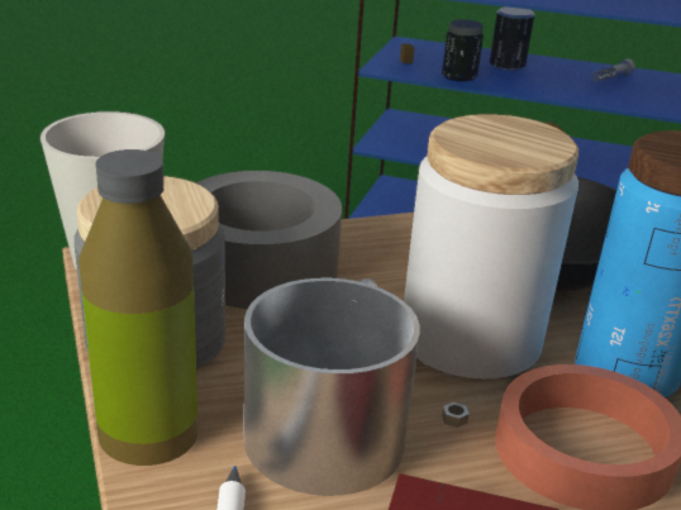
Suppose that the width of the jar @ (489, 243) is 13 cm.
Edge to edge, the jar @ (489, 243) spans 13 cm.
